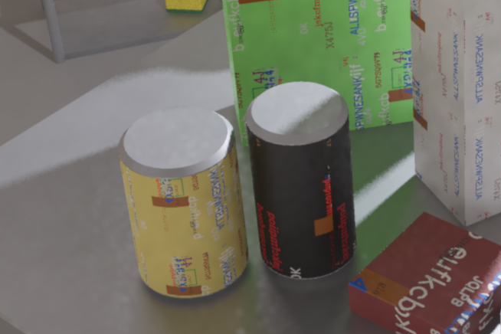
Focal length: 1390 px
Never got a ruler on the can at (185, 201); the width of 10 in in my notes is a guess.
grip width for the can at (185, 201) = 3 in
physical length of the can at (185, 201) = 5 in
